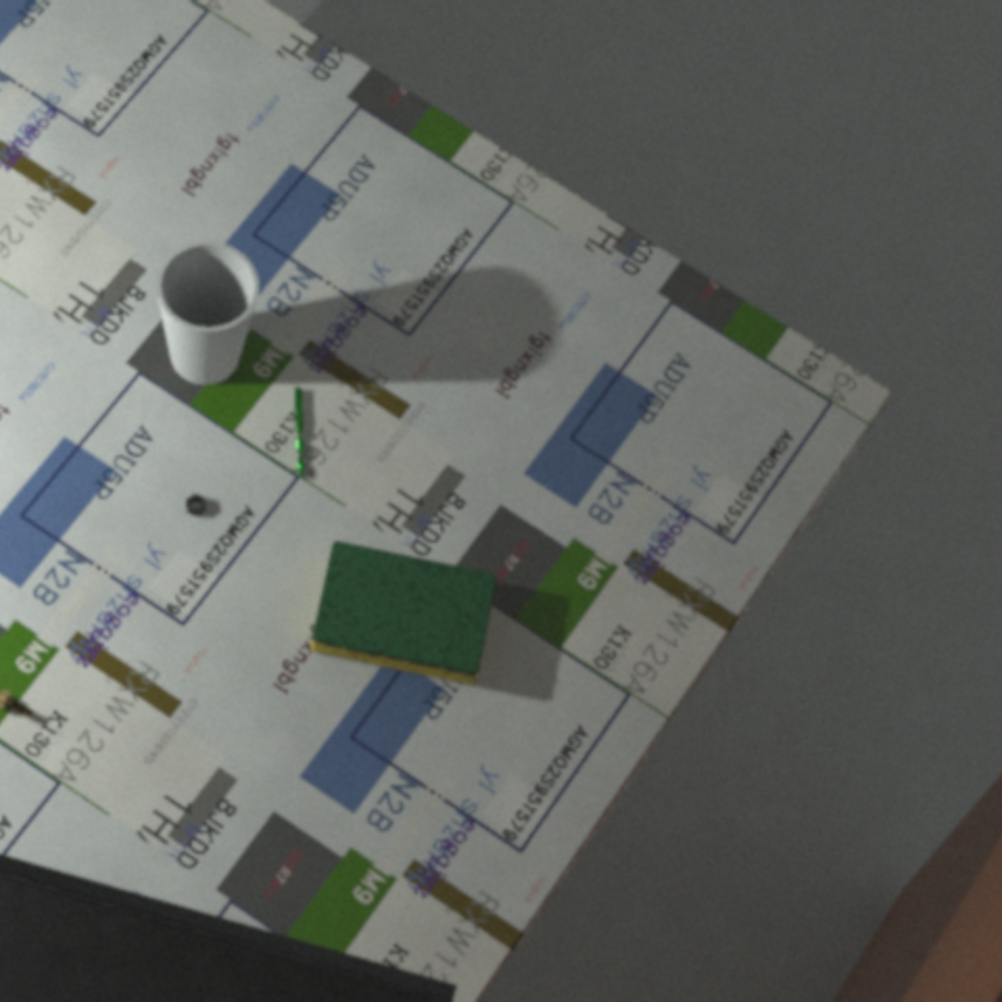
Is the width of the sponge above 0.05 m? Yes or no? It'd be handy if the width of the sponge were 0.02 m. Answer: Yes.
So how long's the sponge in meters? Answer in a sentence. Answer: My estimate is 0.11 m.
